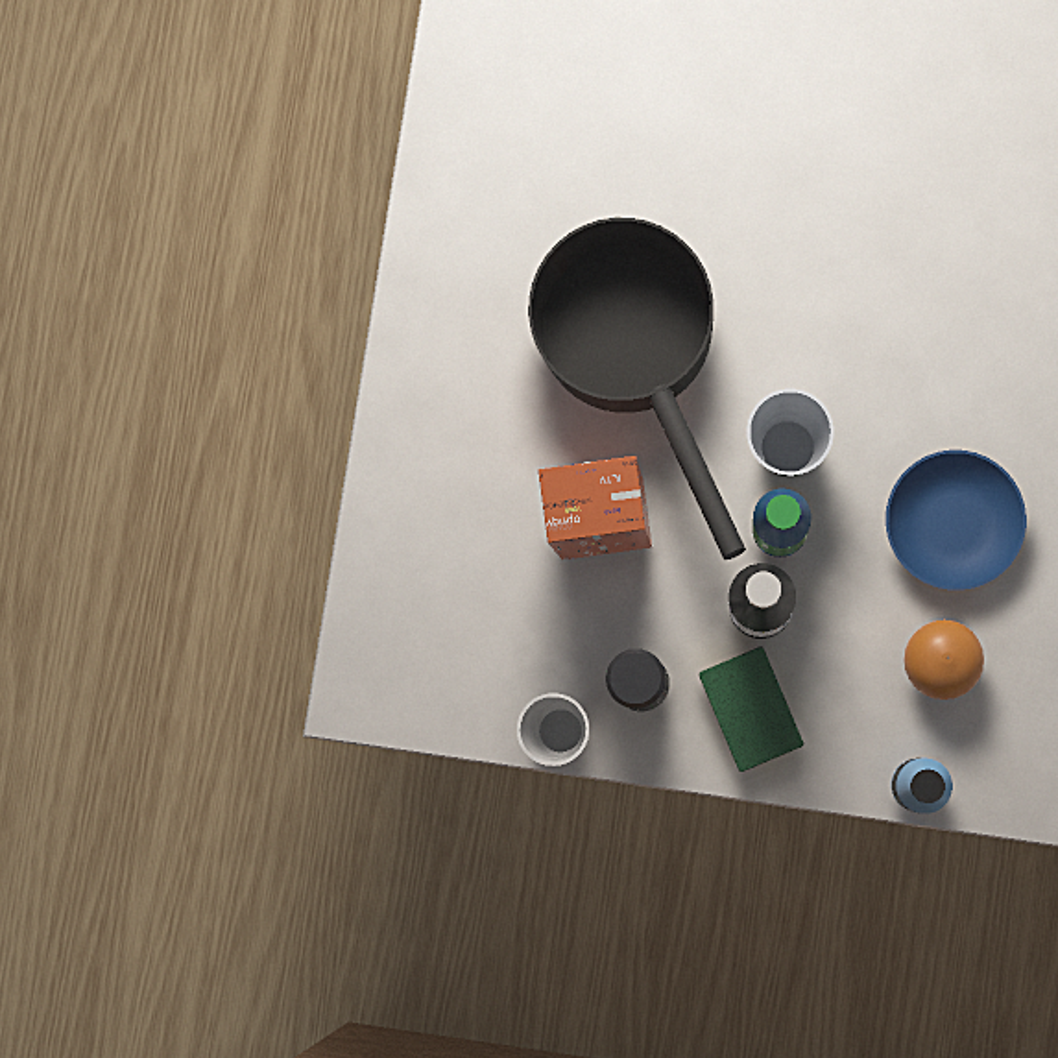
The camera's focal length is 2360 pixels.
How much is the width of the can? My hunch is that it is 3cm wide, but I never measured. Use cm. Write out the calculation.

Depth: about 209.1 cm
Opposite edges: (609, 665), (665, 693)
Apparent size = sqrt((665 - 609)^2 + (693 - 665)^2) = 63 px
True size = depth * apparent size / focal length = 209.1 * 63 / 2360 = 5.6 cm
